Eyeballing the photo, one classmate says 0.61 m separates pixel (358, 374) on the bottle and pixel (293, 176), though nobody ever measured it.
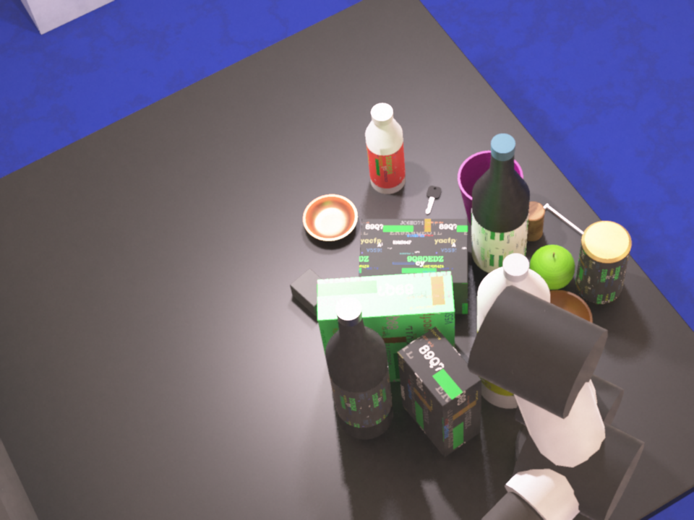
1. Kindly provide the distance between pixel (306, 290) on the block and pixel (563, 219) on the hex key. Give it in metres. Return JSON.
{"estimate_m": 0.39}
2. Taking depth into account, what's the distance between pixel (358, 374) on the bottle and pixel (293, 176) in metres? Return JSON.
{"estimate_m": 0.48}
